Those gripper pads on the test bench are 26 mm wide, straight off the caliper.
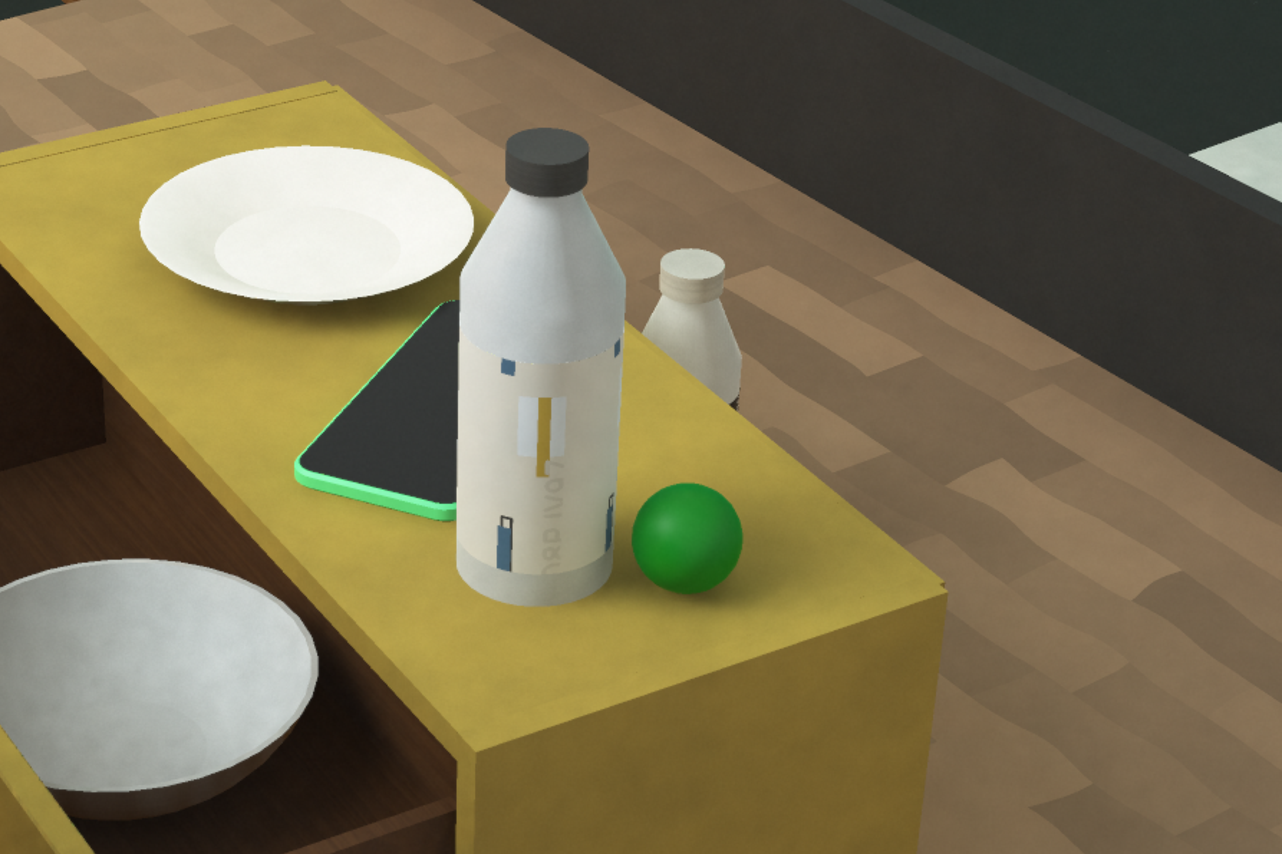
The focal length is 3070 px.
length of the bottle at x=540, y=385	187 mm
